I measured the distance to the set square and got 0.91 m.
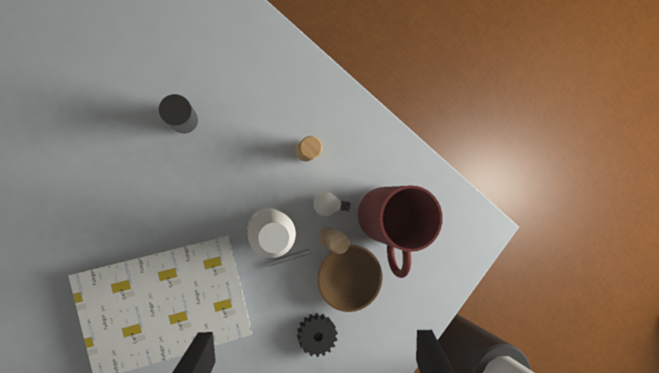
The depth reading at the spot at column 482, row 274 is 0.59 m.
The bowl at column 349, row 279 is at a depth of 0.55 m.
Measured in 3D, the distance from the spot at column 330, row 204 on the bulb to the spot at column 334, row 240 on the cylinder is 0.05 m.
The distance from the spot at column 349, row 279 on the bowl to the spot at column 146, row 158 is 0.29 m.
